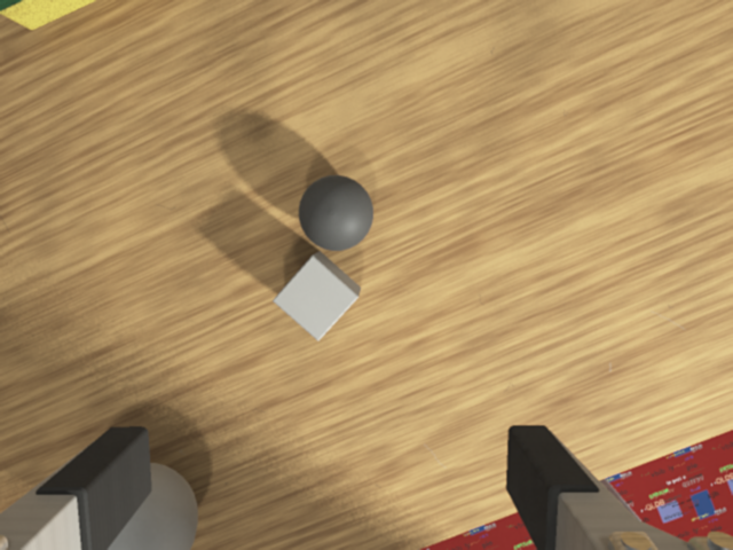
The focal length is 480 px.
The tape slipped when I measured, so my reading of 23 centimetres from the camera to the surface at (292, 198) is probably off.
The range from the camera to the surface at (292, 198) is 27.2 centimetres.
